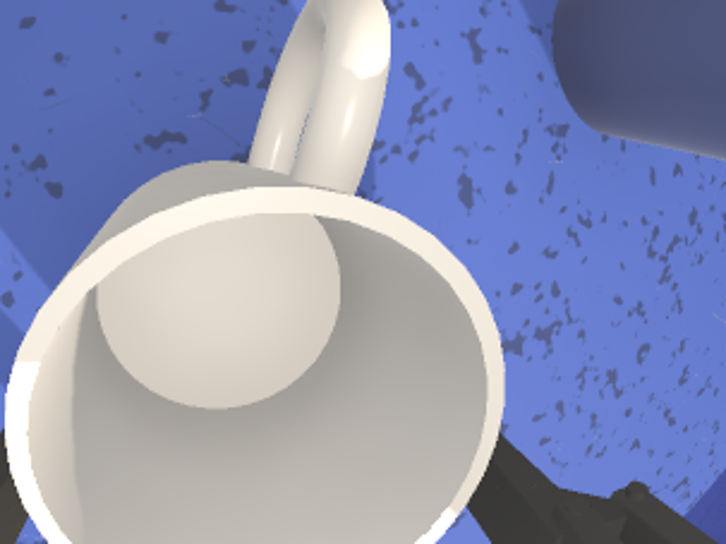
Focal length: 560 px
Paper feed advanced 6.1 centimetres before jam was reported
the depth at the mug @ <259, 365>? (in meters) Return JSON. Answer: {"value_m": 0.145}
